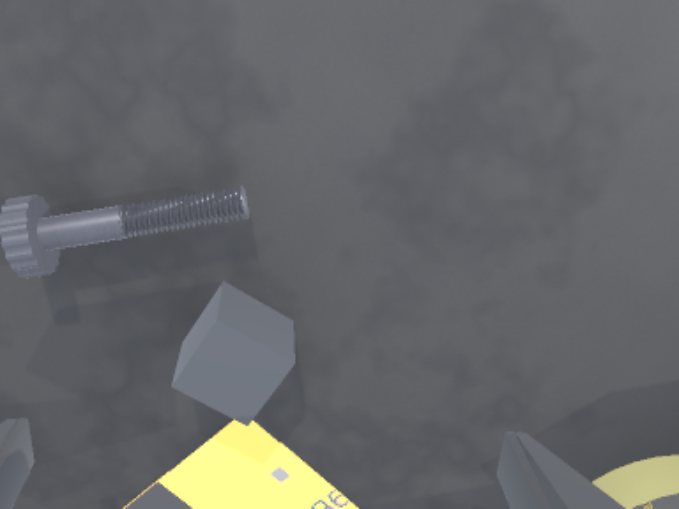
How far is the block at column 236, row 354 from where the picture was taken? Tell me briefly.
Roughly 16.5 cm from the viewpoint.
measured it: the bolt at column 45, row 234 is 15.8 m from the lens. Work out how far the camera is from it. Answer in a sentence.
About 15.8 cm, going by the photo. Is 15.8 m a typo?
